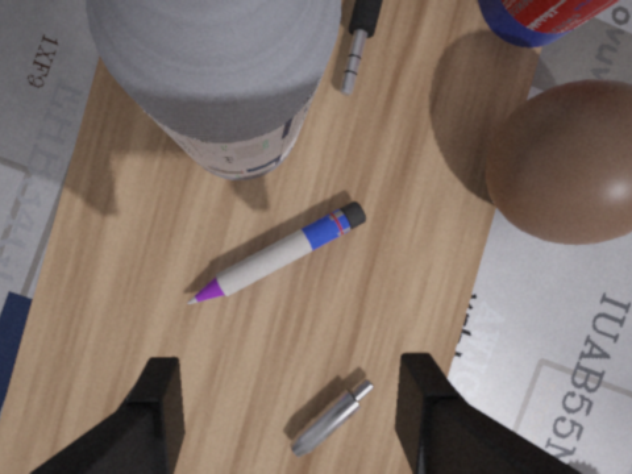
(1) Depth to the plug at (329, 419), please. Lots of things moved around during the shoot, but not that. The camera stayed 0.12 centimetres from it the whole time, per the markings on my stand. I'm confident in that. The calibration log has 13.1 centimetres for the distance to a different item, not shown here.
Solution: It looks closer to 18.8 centimetres, so I'd double-check that 0.12 centimetres.
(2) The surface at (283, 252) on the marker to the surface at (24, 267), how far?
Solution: Approx. 12.3 centimetres.
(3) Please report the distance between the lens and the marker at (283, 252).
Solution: Approx. 18.2 centimetres.
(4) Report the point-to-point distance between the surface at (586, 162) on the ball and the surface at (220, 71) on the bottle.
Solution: Approx. 13.2 centimetres.
